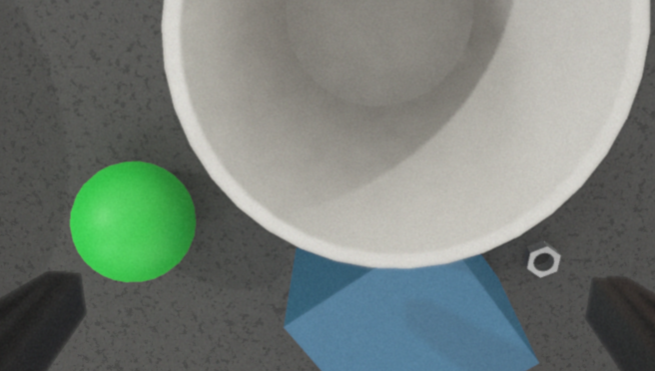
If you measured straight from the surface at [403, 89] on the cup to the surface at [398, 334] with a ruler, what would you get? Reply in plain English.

The straight-line distance between the surface at [403, 89] on the cup and the surface at [398, 334] is 7.1 cm.

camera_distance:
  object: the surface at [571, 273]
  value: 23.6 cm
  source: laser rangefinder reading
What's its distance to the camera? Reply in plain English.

The distance from the camera to the surface at [571, 273] is 23.6 cm.

